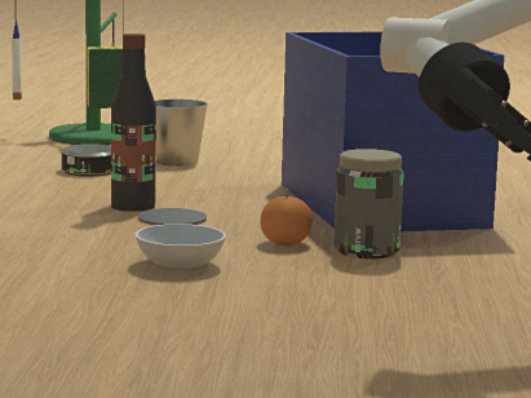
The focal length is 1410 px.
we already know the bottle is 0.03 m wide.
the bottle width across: 0.03 m
